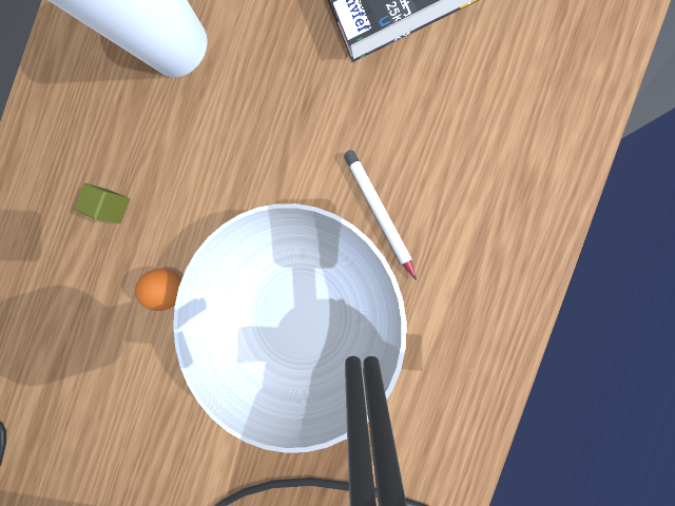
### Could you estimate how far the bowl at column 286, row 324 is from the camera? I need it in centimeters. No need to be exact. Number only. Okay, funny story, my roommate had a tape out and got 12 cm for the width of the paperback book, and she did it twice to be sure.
24

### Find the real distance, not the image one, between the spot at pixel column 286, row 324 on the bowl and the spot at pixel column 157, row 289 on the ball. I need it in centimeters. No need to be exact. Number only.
10

